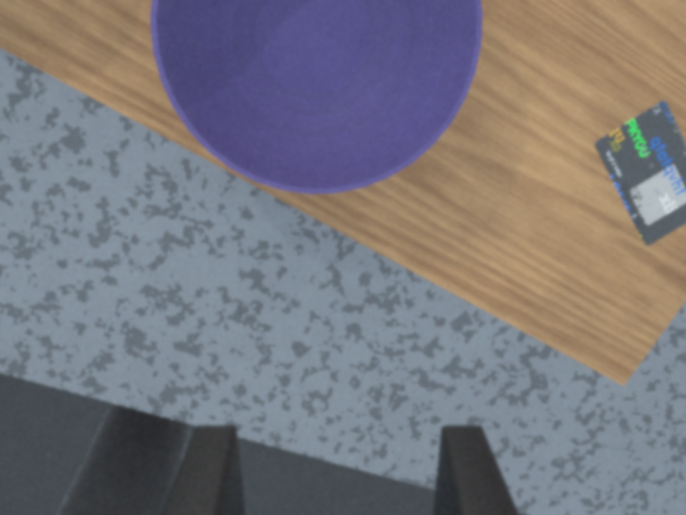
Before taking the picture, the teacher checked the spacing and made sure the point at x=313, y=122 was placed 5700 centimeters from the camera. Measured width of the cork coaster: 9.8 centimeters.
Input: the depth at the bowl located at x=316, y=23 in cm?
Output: 38.1 centimeters
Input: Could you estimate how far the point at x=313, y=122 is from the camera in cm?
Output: About 39.2 centimeters, going by the photo. Is 5700 centimeters a typo?
